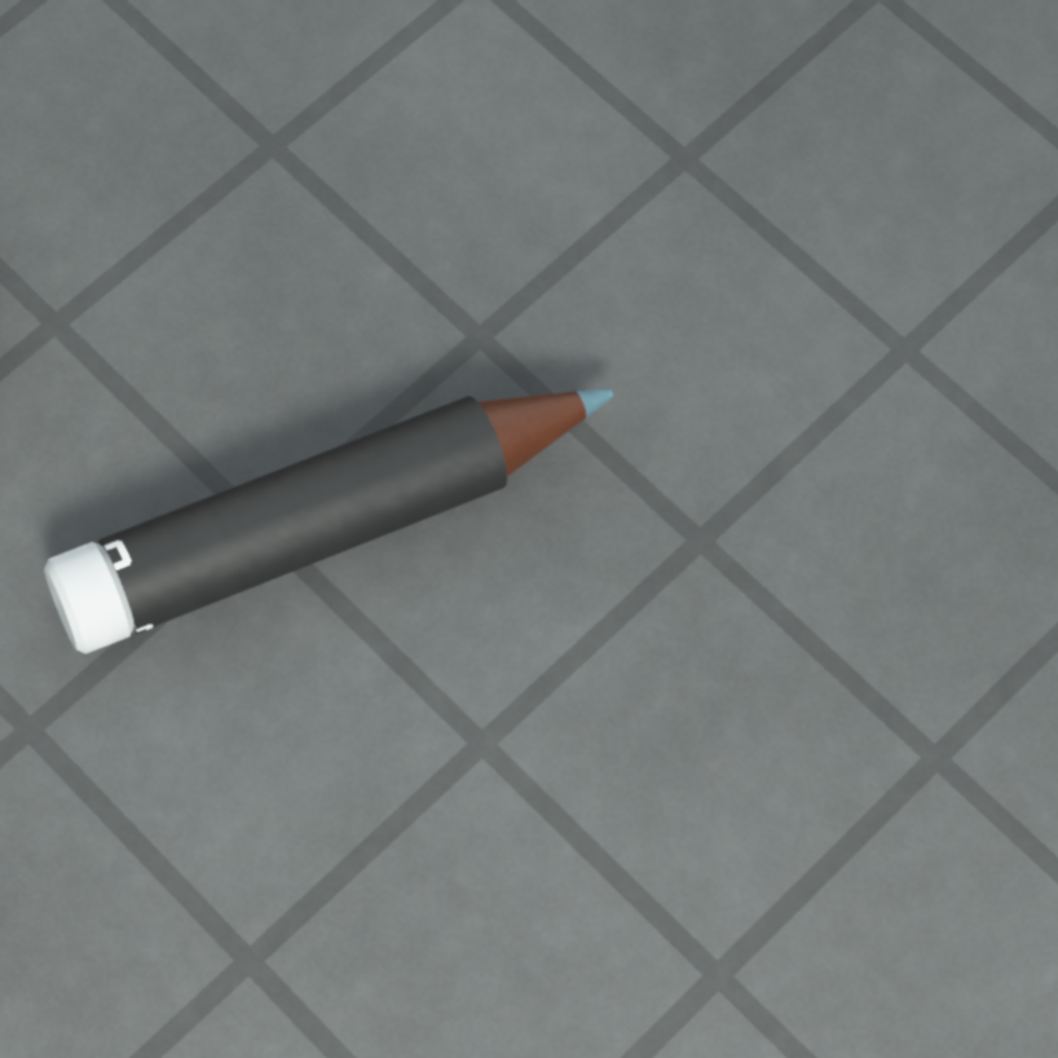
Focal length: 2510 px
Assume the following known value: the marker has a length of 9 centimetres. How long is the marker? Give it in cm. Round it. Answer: 9 centimetres
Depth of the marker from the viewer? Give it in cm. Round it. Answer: roughly 36 centimetres
